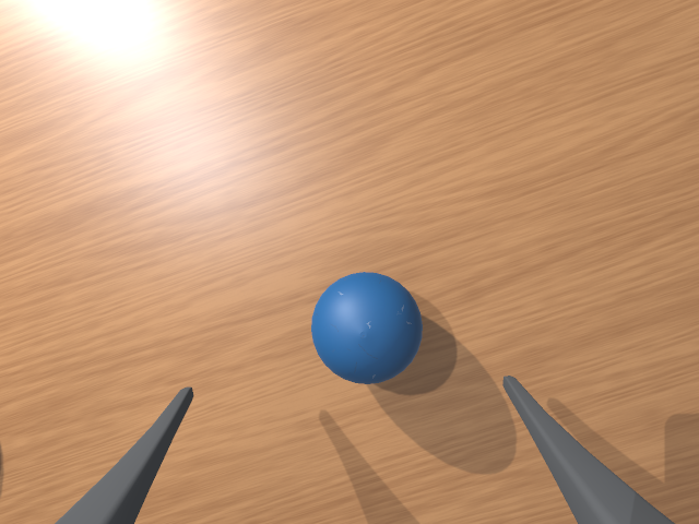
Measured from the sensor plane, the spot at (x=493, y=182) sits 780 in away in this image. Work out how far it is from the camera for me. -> 780 in can't be right. It looks like about 6.5 in.
